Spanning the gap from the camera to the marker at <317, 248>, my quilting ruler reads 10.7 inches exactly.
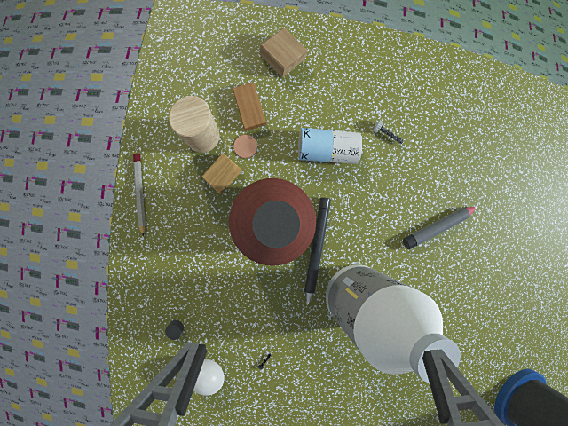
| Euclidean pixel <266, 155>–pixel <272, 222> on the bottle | 4.7 inches |
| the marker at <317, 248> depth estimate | 10.7 inches |
